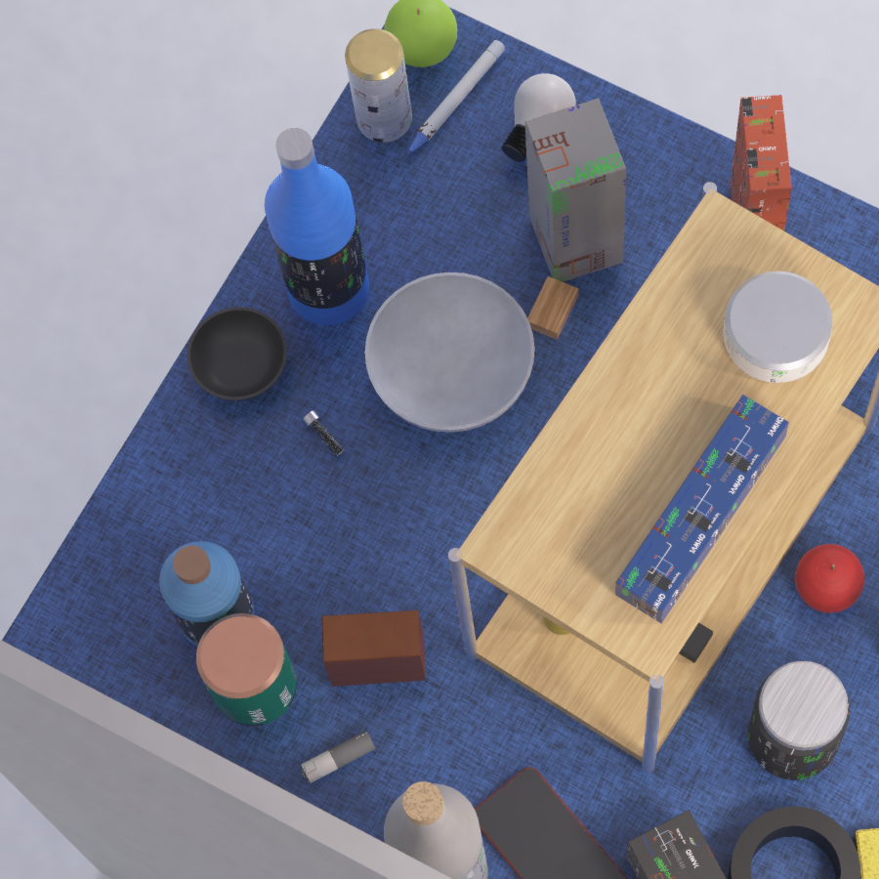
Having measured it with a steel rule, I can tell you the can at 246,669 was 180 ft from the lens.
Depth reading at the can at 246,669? It looks closer to 7.1 ft, so I'd double-check that 180 ft.
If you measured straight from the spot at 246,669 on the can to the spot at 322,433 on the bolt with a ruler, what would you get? 0.9 ft
